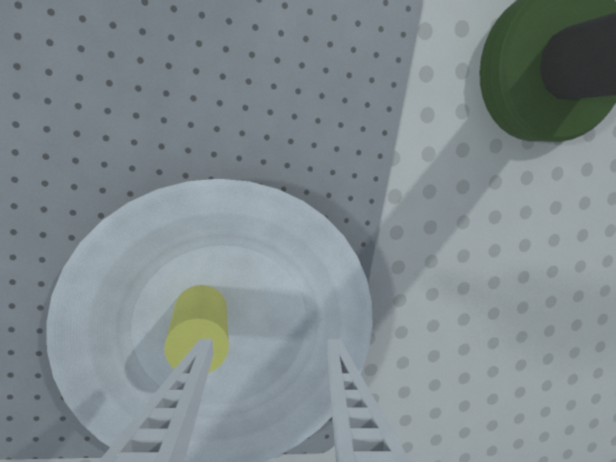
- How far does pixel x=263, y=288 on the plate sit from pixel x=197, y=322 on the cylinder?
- About 2.3 in.
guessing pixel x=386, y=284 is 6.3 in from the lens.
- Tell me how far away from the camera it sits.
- I'd estimate 10.6 in.
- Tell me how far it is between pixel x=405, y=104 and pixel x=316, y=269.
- The distance is about 4.4 in.
